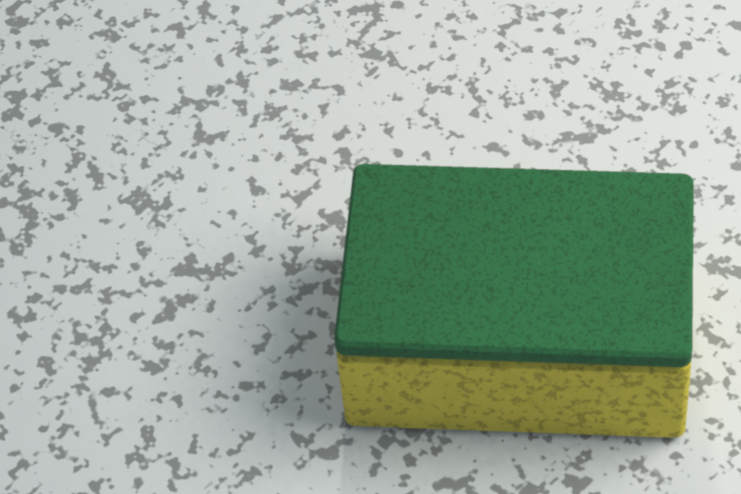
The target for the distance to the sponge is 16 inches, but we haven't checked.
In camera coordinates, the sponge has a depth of 23 inches.
